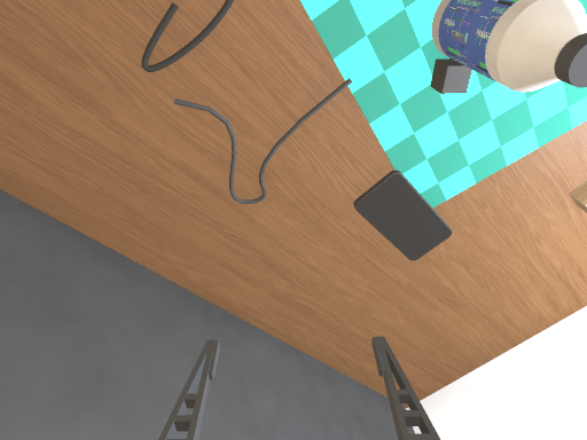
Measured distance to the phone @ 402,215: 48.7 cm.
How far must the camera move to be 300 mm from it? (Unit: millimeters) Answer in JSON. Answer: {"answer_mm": 187}
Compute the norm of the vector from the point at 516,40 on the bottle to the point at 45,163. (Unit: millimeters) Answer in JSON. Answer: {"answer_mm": 432}
